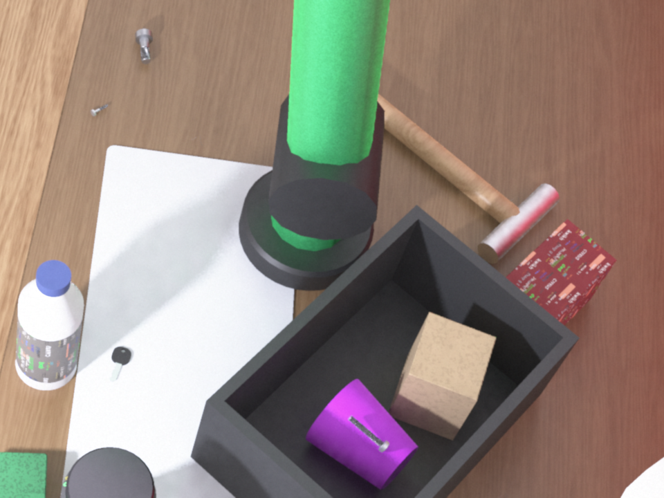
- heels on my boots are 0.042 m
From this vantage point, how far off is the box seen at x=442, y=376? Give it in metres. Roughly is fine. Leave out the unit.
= 1.5
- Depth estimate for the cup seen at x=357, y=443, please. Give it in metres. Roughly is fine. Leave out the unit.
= 1.4
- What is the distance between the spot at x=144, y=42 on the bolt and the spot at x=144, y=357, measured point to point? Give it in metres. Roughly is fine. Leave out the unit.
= 0.4
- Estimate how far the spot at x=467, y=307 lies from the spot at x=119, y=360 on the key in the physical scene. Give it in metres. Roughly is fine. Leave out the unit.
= 0.3
